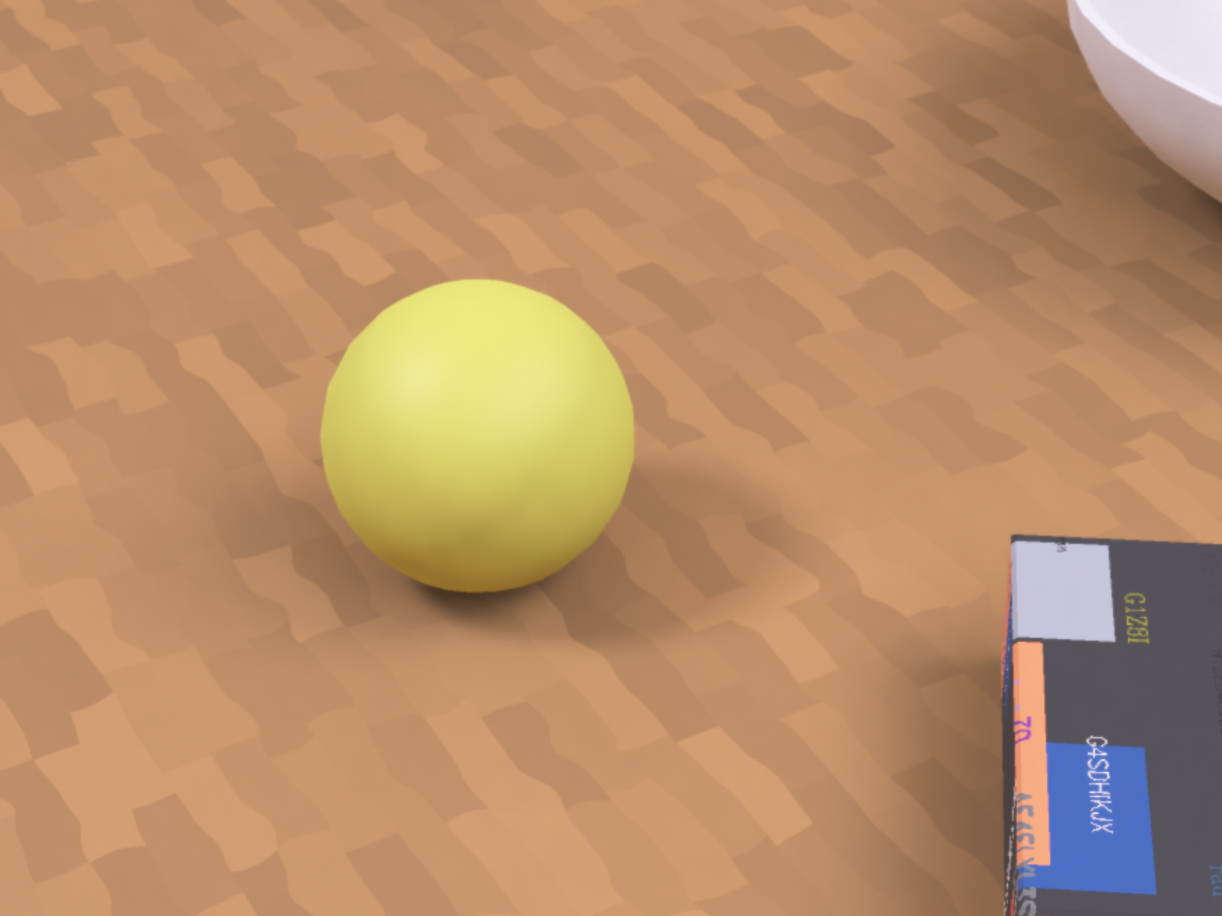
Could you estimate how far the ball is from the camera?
43.5 centimeters

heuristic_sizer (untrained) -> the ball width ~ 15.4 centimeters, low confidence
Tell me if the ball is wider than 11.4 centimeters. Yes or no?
no

